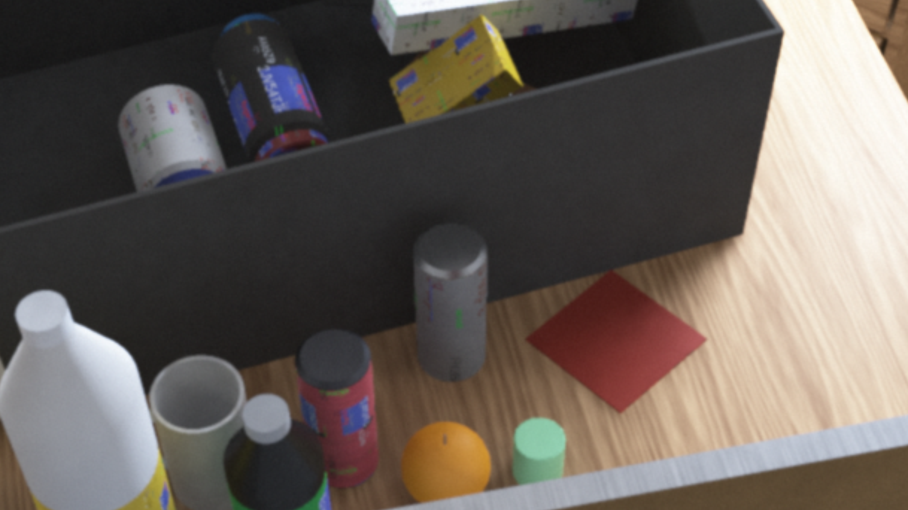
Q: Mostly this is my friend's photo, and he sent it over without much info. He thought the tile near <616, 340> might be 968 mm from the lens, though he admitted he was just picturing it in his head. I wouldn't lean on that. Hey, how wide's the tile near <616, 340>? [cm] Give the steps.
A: Depth ≈ 128.1 cm
Edges: (568, 302), (664, 376)
Span in pixels = √((664 − 568)² + (376 − 302)²) = 121 px
Focal length ≈ 1630 px
True span = depth × span in pixels / focal length = 128.1 × 121 / 1630 = 9.5 cm
